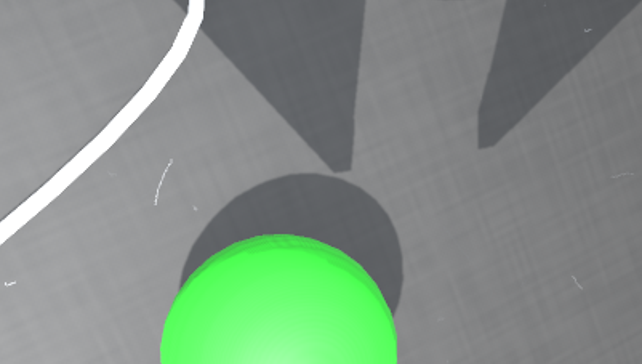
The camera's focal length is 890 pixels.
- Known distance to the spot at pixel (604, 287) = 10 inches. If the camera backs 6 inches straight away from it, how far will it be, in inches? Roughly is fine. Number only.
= 16
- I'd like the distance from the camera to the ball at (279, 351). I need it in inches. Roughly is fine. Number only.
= 7
